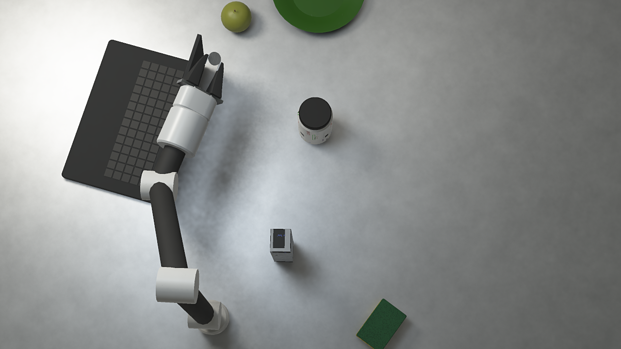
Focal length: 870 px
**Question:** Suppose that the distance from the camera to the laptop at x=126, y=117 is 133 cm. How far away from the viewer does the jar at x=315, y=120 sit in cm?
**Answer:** 124 cm

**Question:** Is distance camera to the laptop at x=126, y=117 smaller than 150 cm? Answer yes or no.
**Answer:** yes

